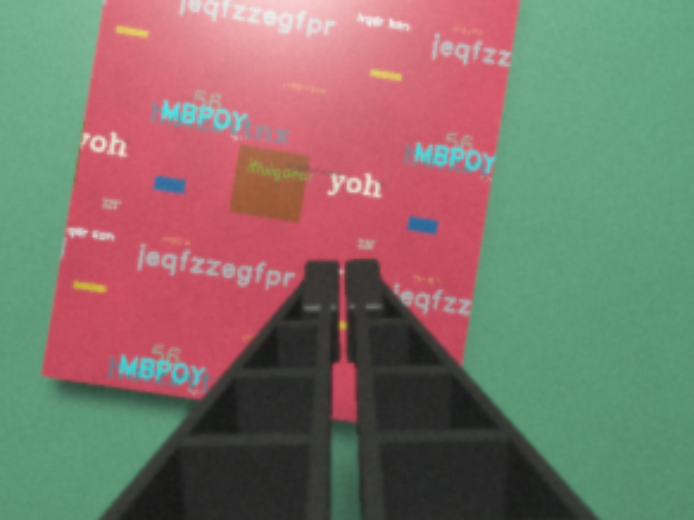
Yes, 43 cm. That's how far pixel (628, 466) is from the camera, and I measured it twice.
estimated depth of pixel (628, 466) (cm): 43
